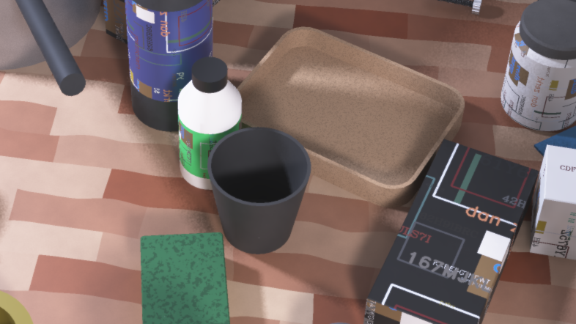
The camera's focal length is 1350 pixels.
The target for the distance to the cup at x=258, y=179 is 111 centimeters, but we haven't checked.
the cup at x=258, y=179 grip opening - 8 centimeters
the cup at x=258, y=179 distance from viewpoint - 116 centimeters
